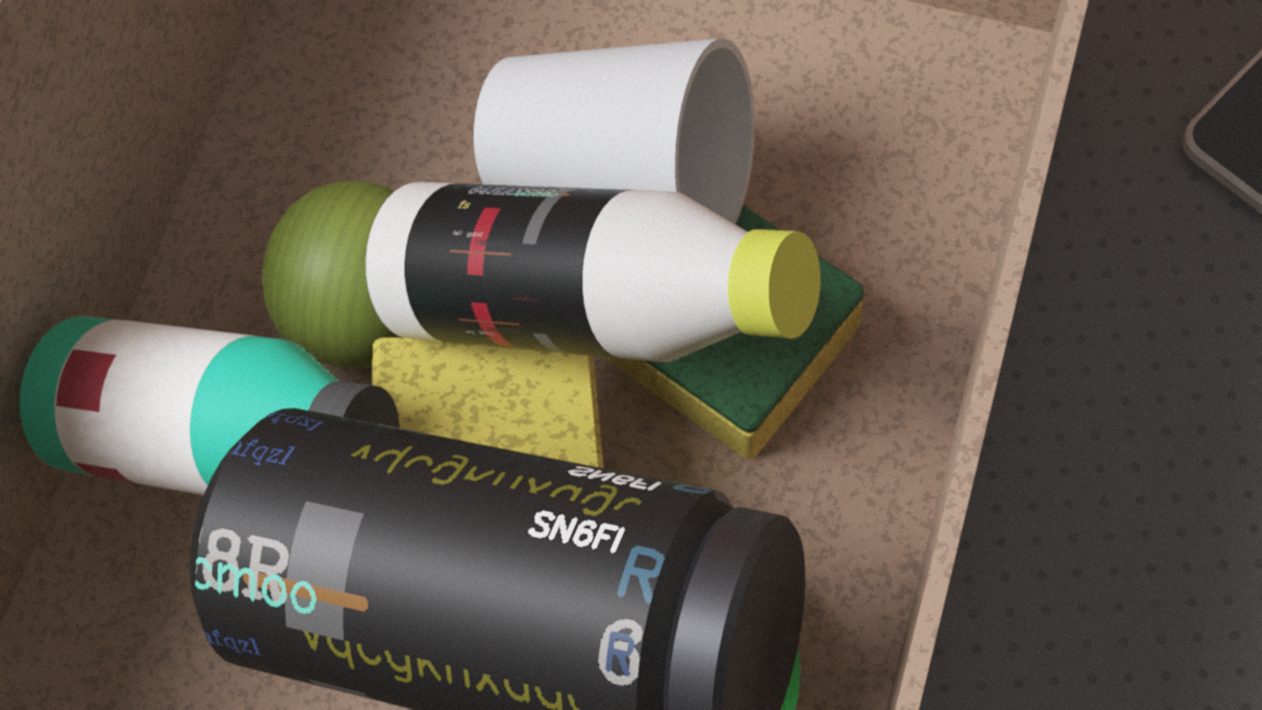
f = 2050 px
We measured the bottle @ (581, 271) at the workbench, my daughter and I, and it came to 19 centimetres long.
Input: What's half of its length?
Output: 9.5 centimetres
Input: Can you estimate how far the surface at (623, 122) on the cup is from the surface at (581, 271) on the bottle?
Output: about 10.3 centimetres
